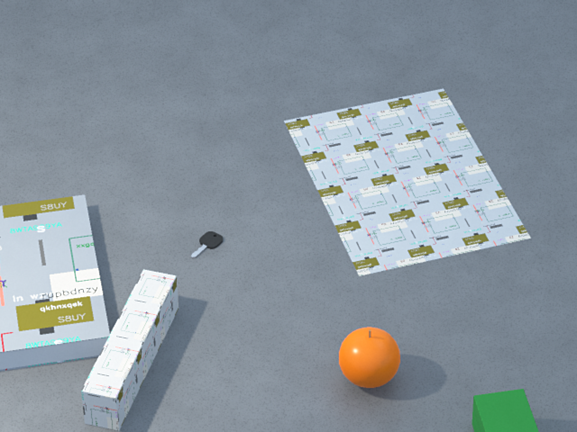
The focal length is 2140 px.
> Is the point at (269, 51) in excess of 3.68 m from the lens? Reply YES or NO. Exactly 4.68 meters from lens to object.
YES
